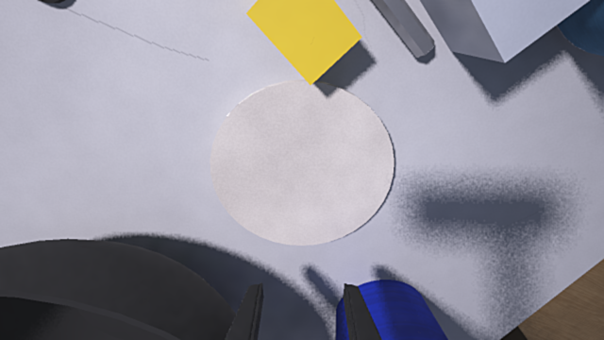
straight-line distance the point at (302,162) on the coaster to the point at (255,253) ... 65 mm
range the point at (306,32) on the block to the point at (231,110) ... 48 mm
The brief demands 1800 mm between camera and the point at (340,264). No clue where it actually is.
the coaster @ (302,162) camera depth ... 138 mm
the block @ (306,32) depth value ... 101 mm
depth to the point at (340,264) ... 173 mm
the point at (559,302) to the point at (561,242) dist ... 1286 mm
